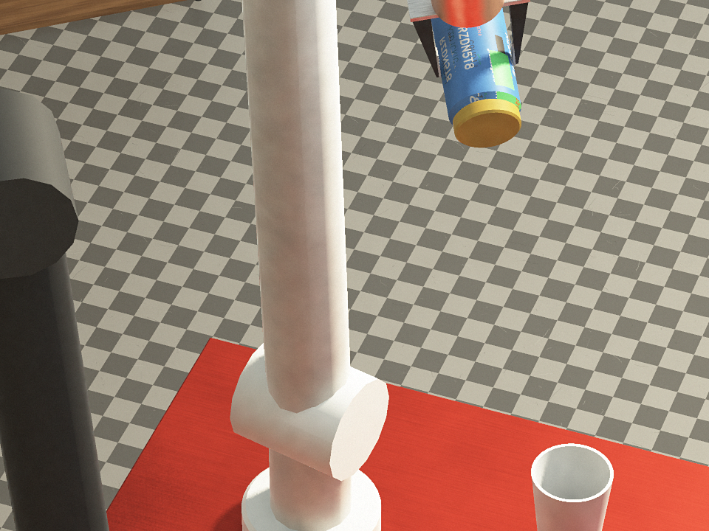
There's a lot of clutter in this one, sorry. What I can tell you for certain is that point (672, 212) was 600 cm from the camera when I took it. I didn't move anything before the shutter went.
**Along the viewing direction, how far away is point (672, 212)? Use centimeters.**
600 cm

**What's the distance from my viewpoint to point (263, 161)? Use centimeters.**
Approximately 376 cm

